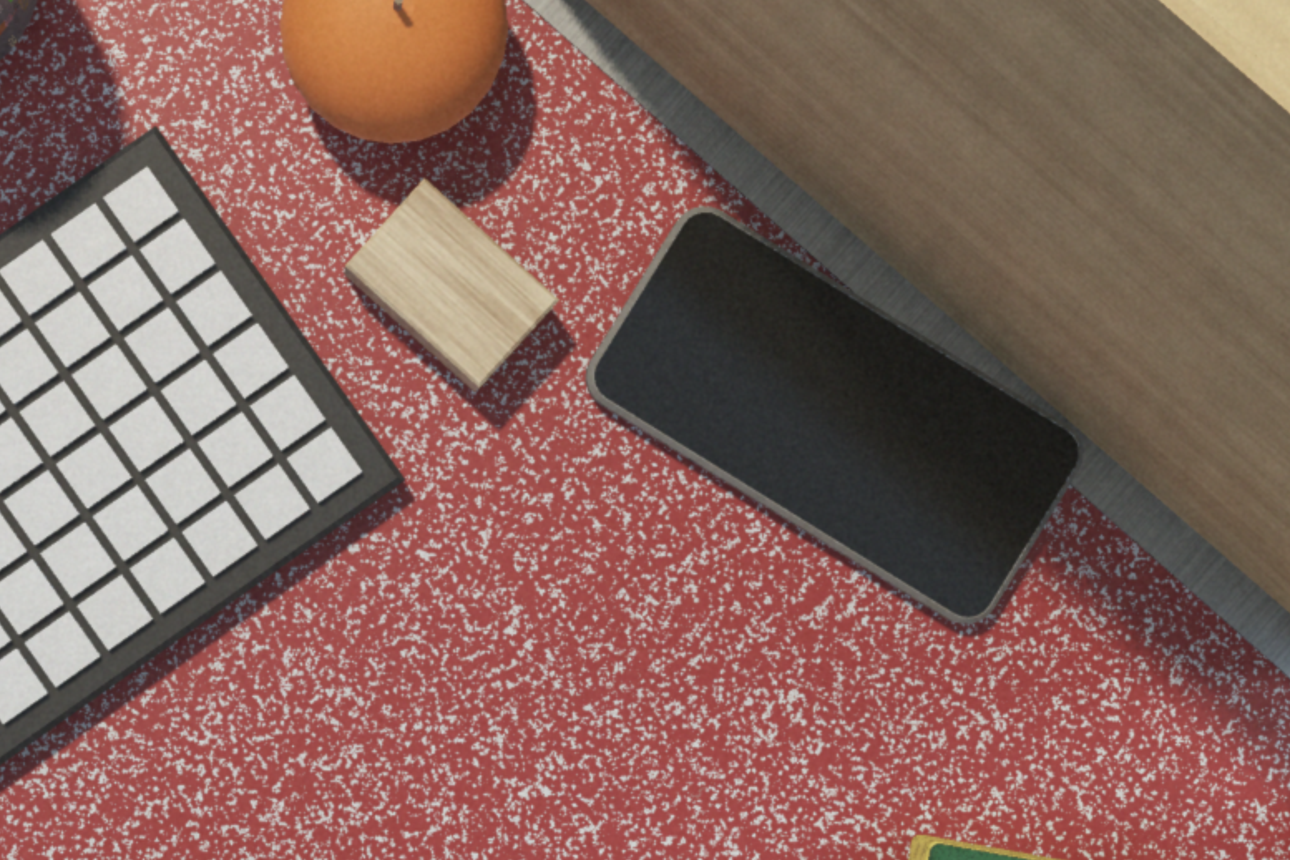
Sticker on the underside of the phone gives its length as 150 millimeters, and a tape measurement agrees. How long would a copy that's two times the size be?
300 millimeters
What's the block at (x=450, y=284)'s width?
39 millimeters
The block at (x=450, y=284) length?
56 millimeters
